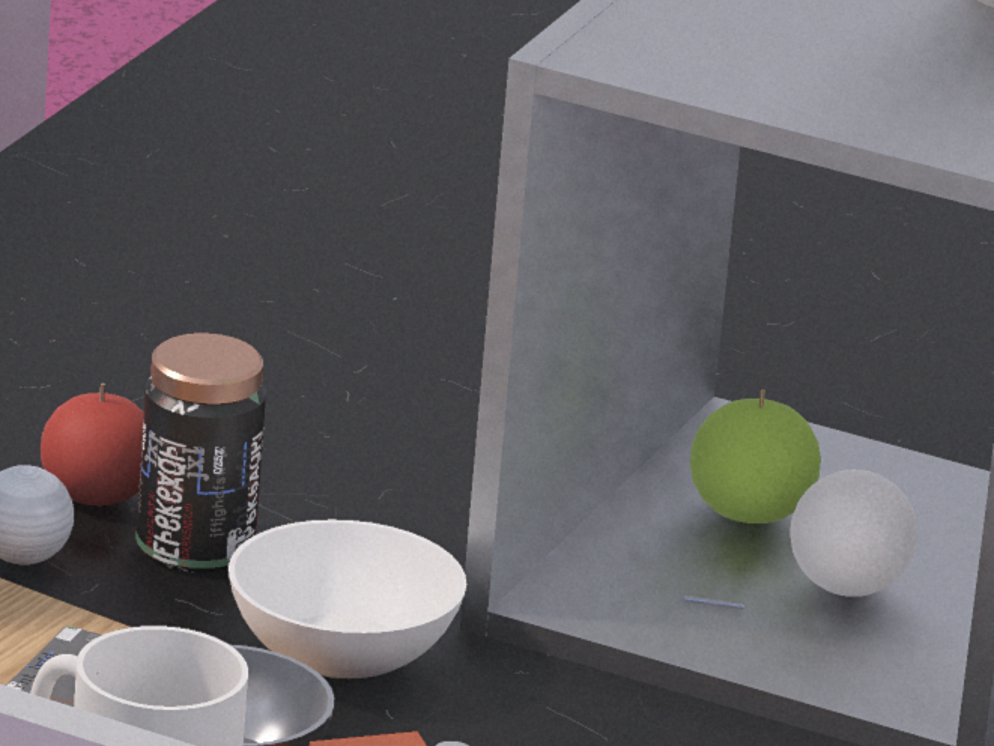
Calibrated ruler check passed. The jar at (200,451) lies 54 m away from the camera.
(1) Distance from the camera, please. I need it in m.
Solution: About 3.75 m, going by the photo. Is 54 m a typo?
